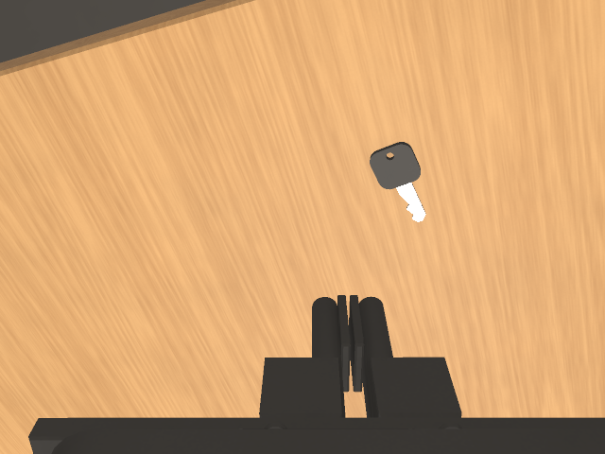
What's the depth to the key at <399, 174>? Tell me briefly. The depth of the key at <399, 174> is 30.1 centimetres.
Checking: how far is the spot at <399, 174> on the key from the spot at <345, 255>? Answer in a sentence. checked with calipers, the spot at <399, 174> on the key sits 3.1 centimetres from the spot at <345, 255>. The segment joining the spot at <399, 174> on the key and the spot at <345, 255> has a length of 3.1 centimetres.
